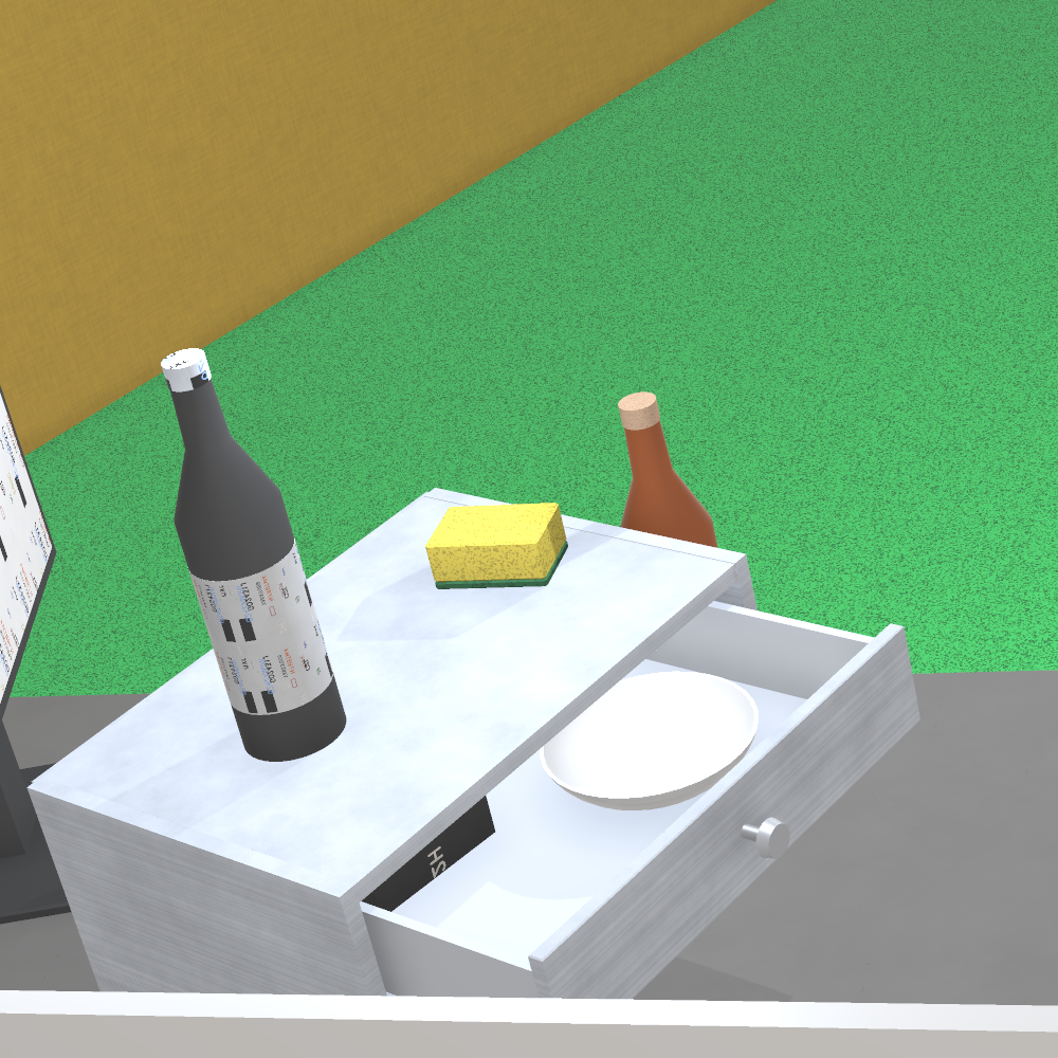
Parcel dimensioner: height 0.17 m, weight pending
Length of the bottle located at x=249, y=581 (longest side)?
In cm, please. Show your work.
Distance ≈ 193.6 cm
Edge pixels: (180, 350), (302, 757)
Apparent size = √((302 - 180)² + (757 - 350)²) = 425 px
Focal length ≈ 2820 px
Physical size = distance × apparent size / focal length = 193.6 × 425 / 2820 = 29.2 cm
